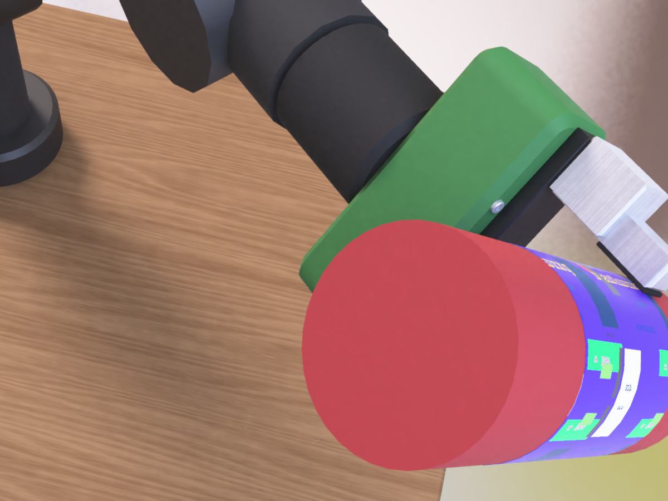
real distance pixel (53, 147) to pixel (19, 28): 5.7 inches.
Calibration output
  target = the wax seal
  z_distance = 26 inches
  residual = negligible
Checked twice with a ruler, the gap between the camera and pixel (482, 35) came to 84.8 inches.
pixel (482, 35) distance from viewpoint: 84.8 inches.
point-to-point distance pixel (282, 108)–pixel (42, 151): 18.5 inches.
